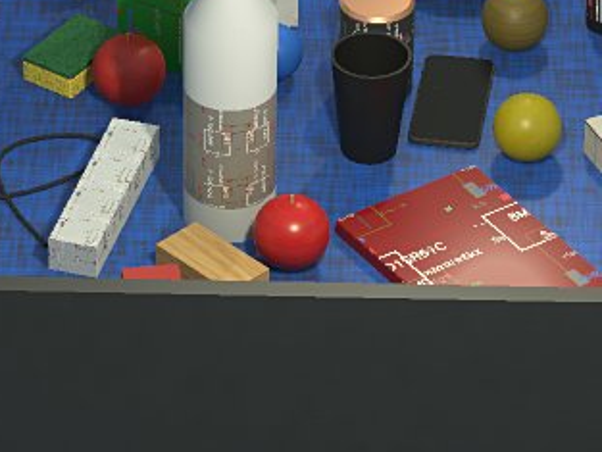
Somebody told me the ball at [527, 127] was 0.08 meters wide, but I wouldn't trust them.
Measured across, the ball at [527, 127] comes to 0.06 meters.
